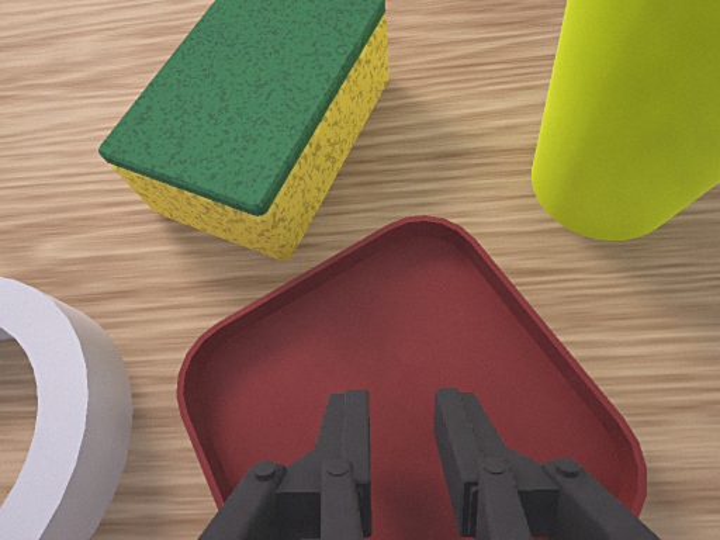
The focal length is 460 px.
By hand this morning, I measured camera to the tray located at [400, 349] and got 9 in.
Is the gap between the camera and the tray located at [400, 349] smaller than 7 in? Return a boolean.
false
